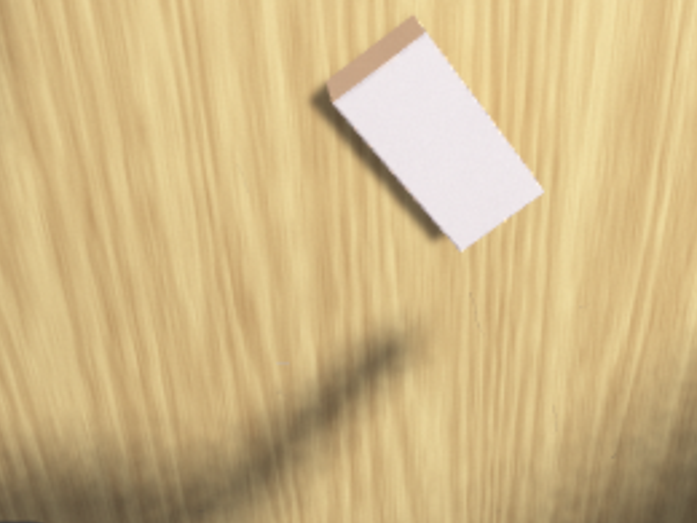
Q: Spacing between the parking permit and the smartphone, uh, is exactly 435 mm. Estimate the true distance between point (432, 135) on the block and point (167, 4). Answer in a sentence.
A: The vector from point (432, 135) on the block to point (167, 4) has a length of 71 mm.
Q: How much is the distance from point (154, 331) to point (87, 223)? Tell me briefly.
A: Straight-line distance, point (154, 331) to point (87, 223): 38 mm.
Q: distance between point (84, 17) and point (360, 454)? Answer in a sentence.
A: As the crow flies, point (84, 17) to point (360, 454) is 161 mm.
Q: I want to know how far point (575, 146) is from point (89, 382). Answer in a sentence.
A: A string stretched from point (575, 146) to point (89, 382) would measure 155 mm.
